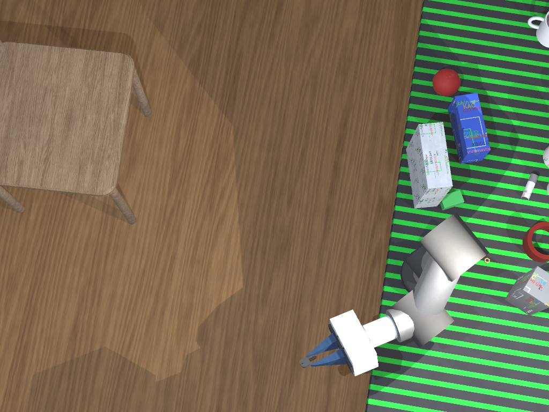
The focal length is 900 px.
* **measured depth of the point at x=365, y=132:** 10.2 ft
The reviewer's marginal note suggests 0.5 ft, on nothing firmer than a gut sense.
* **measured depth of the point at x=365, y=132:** 10.2 ft
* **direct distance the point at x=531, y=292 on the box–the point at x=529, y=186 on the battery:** 1.1 ft
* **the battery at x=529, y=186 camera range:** 7.8 ft
